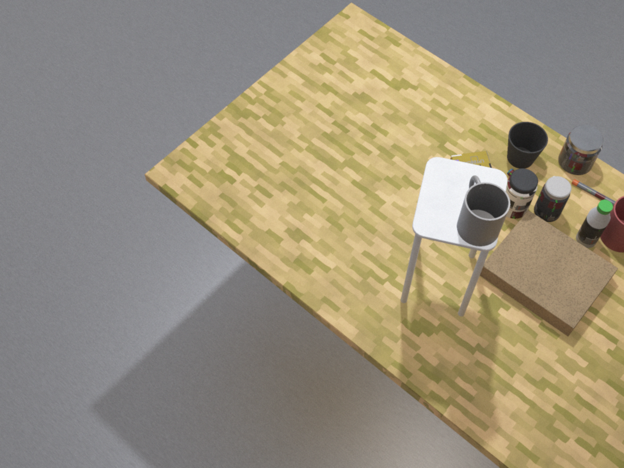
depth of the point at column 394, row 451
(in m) 2.48 m
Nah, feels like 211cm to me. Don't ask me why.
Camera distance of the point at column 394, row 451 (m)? 2.48 m
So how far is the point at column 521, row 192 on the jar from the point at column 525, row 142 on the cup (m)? 0.23 m
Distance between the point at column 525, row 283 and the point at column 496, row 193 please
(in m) 0.36 m
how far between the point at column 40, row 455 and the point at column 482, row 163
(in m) 1.56 m
